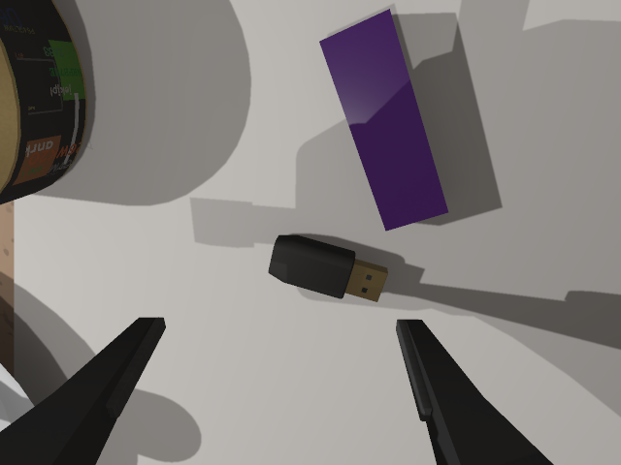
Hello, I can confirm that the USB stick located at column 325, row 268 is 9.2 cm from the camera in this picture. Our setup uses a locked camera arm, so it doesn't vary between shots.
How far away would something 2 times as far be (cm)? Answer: 18.4 cm
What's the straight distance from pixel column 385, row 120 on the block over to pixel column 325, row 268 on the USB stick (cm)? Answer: ~3.7 cm
